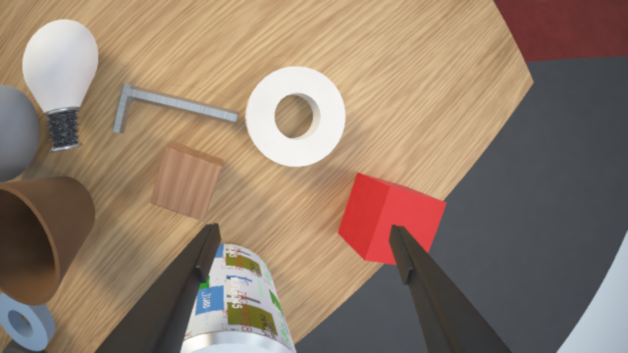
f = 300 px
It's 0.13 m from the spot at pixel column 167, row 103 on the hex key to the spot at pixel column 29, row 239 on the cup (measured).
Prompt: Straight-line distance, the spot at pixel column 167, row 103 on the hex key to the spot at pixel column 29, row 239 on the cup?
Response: The direct distance between the spot at pixel column 167, row 103 on the hex key and the spot at pixel column 29, row 239 on the cup works out to 0.13 m.

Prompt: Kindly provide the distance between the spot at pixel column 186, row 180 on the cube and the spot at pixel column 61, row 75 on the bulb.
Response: Going straight from the spot at pixel column 186, row 180 on the cube to the spot at pixel column 61, row 75 on the bulb covers 0.09 m.

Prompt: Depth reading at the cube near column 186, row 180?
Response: Seen from the camera, the cube near column 186, row 180 lies at a depth of 0.15 m.

